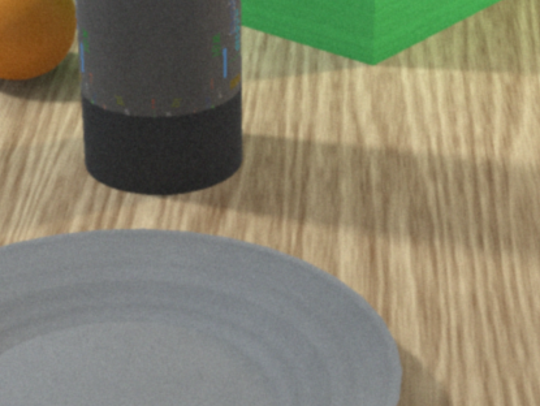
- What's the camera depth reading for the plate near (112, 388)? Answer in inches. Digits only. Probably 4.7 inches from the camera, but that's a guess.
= 26.3
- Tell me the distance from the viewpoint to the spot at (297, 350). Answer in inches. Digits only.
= 26.8
